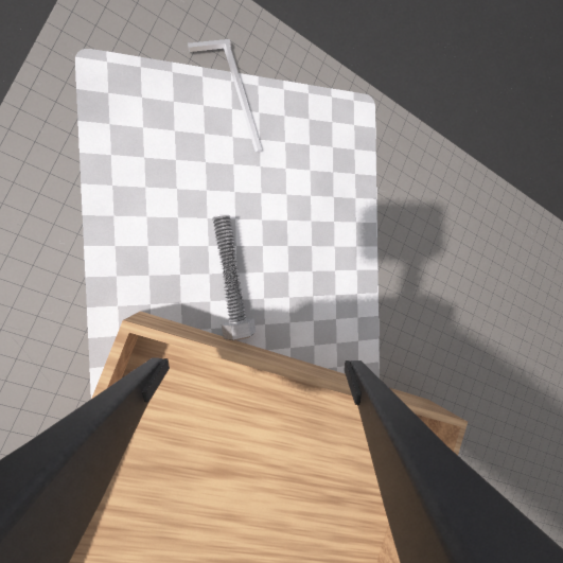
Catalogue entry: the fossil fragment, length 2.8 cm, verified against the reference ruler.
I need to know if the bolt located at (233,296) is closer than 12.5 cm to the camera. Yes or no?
no
